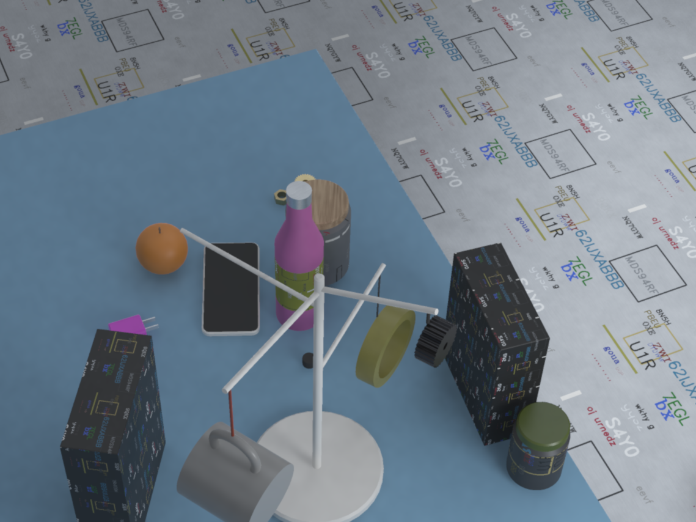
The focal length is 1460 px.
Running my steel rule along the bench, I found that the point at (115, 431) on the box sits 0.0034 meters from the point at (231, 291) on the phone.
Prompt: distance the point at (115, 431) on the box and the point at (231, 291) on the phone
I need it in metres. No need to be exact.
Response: It looks closer to 0.4 meters, so I'd double-check that 0.0034 meters.

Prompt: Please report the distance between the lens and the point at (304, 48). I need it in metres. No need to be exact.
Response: 3.5 meters.

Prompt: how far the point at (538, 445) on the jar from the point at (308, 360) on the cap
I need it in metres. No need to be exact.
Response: 0.3 meters.

